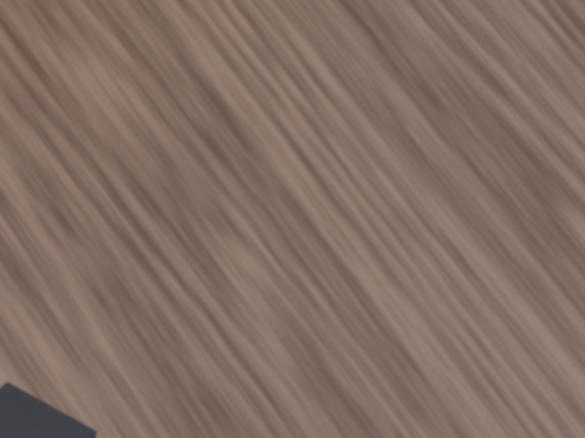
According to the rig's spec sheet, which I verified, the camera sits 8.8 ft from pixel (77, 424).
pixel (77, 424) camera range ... 8.8 ft
